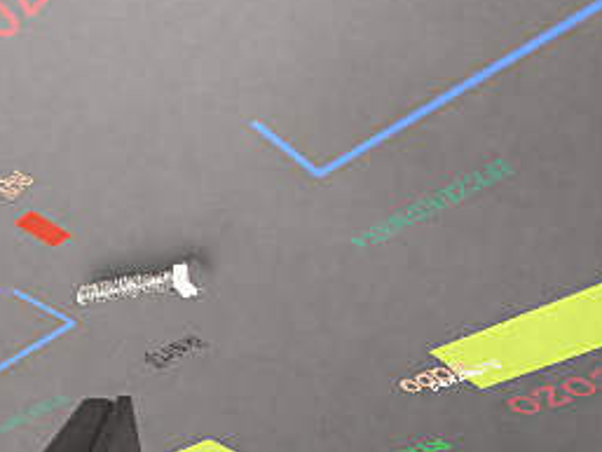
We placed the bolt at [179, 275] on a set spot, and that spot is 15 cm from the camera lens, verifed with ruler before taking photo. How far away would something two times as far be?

30 cm

